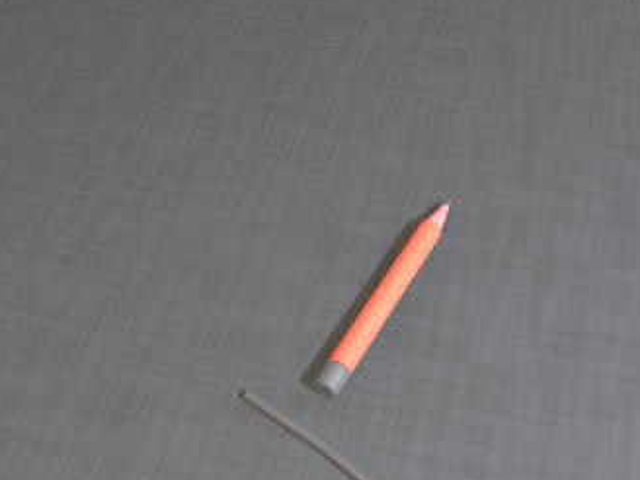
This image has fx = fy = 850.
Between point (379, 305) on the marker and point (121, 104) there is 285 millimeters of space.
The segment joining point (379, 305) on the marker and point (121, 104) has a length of 285 millimeters.
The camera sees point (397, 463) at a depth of 463 millimeters.
